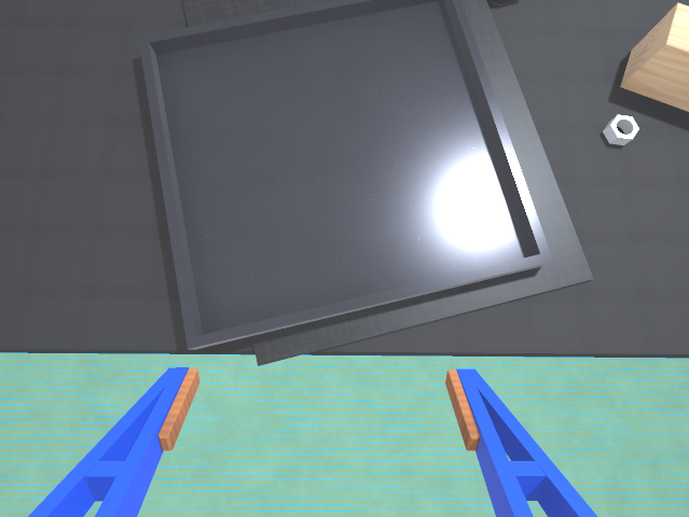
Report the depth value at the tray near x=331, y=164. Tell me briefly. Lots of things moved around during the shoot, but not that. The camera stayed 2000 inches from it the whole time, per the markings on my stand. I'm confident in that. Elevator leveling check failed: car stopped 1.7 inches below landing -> It looks closer to 10.3 inches, so I'd double-check that 2000 inches.
